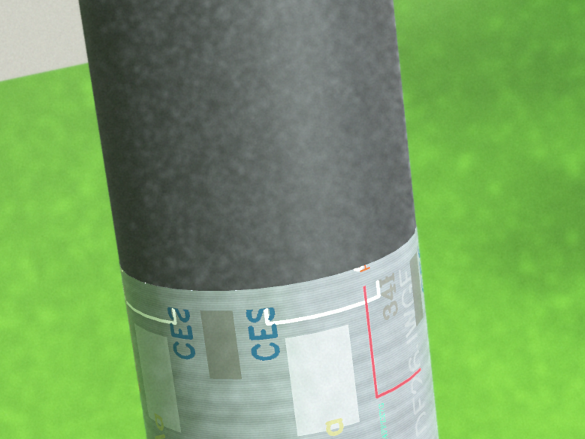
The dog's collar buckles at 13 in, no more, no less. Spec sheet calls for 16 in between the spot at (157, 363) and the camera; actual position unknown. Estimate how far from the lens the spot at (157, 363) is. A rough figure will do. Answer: 19 in
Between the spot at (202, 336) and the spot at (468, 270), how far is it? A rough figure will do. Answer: 93 in
